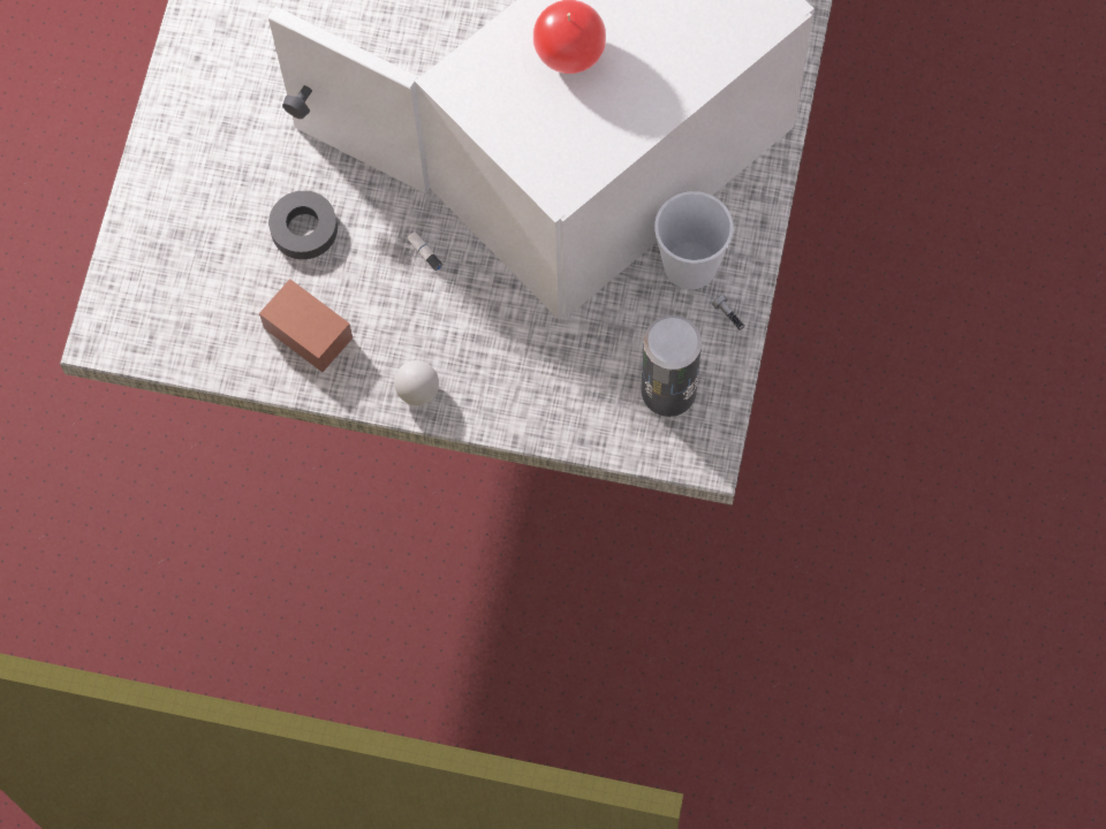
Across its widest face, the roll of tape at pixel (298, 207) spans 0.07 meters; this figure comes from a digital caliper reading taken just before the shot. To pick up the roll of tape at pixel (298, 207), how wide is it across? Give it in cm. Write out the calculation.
Actual span ≈ 7.0 cm, as given
No estimate is needed, so the answer is 7.0 cm.
